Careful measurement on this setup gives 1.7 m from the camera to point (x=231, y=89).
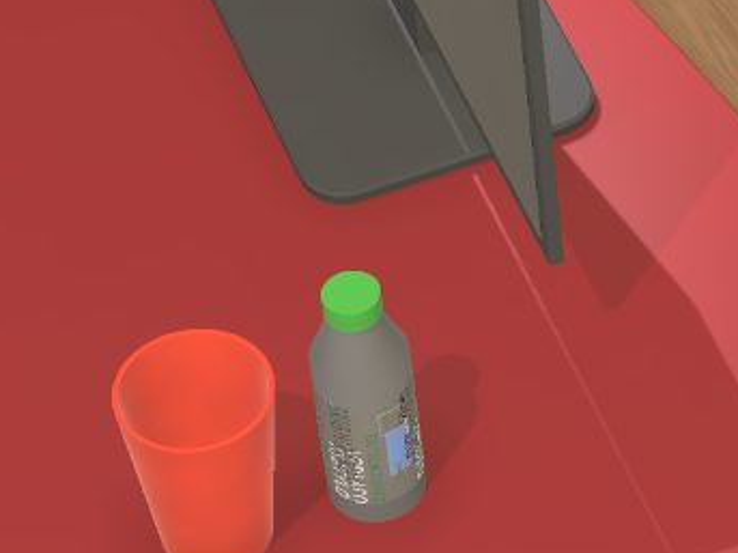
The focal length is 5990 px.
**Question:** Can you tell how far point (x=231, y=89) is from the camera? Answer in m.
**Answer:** 1.7 m.

